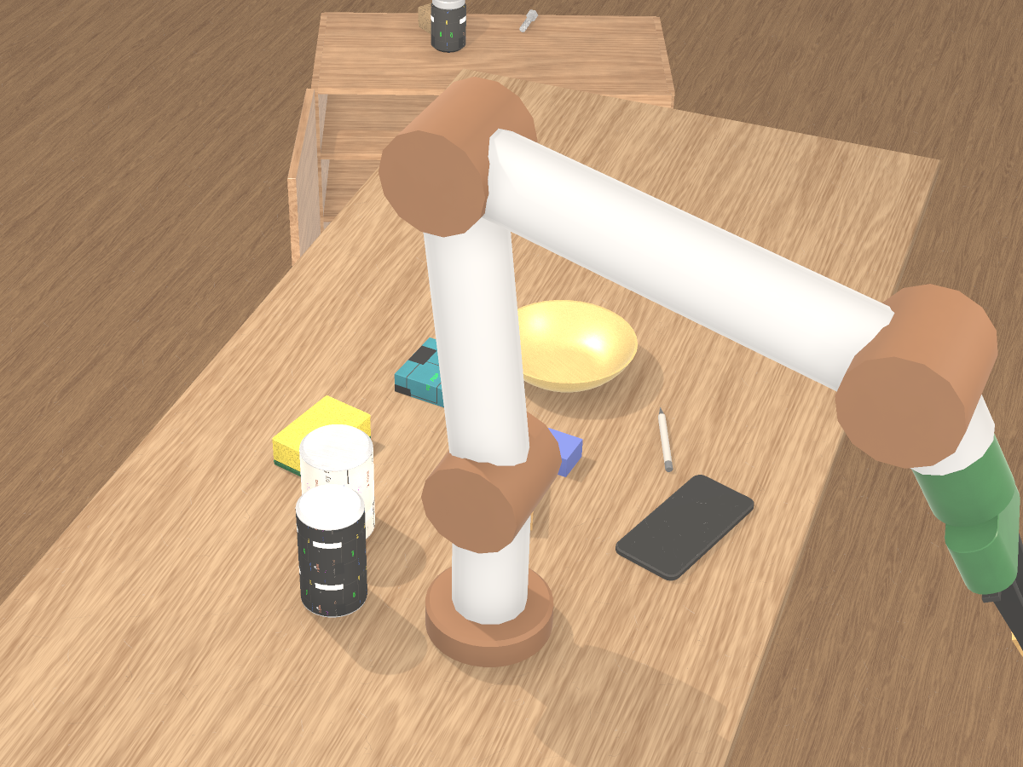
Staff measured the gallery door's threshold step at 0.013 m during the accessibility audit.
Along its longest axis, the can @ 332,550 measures 0.13 m.
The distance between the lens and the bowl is 2.17 m.
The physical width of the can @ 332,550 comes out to 0.06 m.
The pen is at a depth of 2.02 m.
